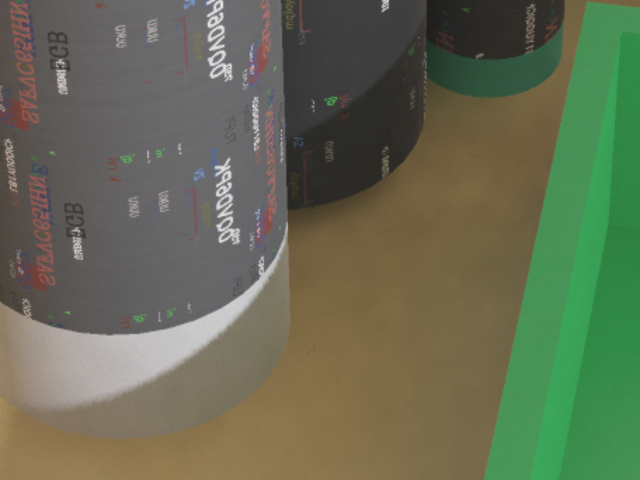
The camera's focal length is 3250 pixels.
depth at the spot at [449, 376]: 34.7in
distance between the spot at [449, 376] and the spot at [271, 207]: 3in
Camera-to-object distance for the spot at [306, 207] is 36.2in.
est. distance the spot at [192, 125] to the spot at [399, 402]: 4.7in
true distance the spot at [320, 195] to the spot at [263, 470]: 3.8in
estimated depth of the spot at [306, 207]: 36.2in
